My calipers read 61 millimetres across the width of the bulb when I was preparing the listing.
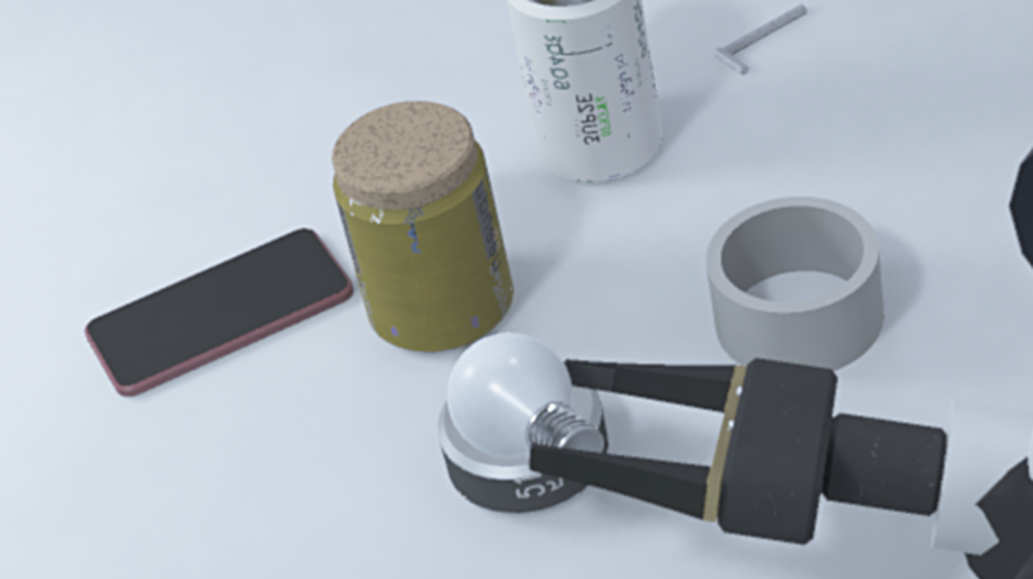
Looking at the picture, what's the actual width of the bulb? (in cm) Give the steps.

Physical size = 6.1 cm, as given
No estimate is needed, so the answer is 6.1 cm.
